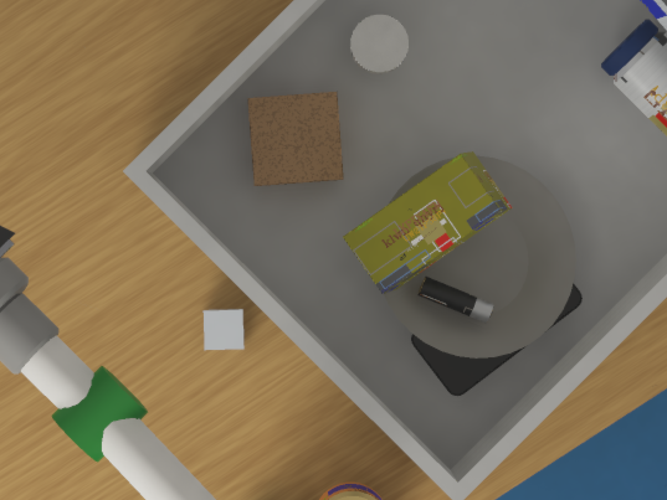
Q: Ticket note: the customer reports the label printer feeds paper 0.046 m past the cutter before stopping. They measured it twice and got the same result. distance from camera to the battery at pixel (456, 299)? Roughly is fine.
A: Relative to the camera, the battery at pixel (456, 299) sits at a depth of 3.6 m.
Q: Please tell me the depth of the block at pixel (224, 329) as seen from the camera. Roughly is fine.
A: The depth of the block at pixel (224, 329) is 3.6 m.
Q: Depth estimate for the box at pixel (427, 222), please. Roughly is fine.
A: In camera coordinates, the box at pixel (427, 222) has a depth of 3.5 m.
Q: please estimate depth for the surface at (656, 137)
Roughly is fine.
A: The depth of the surface at (656, 137) is 3.6 m.
